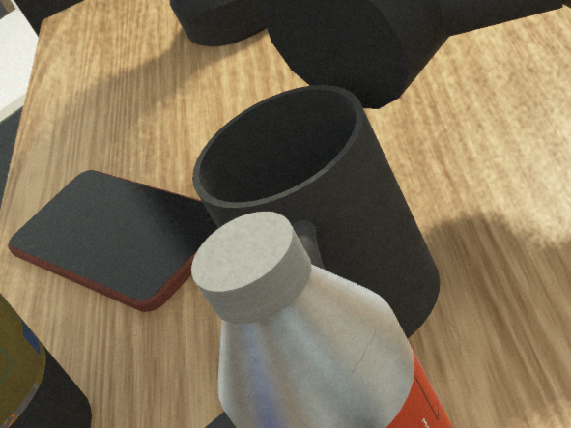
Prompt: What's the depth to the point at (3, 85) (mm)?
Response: 1942 millimetres

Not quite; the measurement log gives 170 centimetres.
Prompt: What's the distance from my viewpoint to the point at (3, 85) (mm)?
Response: 1700 millimetres

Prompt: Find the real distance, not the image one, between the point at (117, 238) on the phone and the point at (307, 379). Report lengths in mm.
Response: 273 millimetres

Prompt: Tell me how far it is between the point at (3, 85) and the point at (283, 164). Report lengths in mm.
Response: 1397 millimetres

